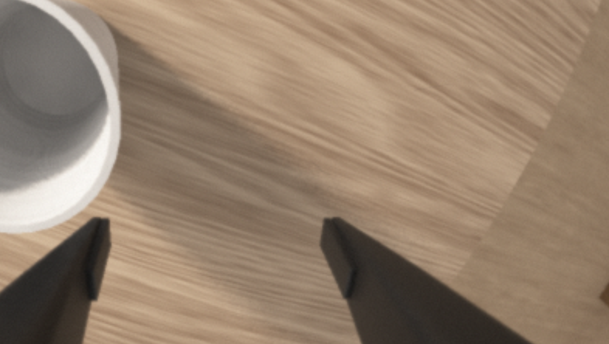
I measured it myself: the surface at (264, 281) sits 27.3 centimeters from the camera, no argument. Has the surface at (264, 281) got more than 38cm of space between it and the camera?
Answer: No.
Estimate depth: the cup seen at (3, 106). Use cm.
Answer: 18cm.
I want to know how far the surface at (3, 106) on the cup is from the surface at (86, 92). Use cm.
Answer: 3.9cm.
